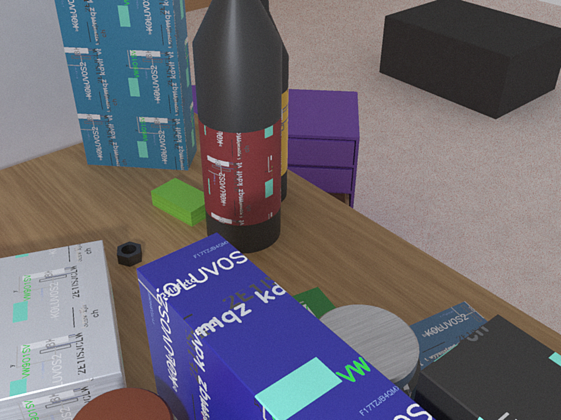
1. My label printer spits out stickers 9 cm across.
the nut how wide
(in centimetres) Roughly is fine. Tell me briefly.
The nut: about 3 cm.
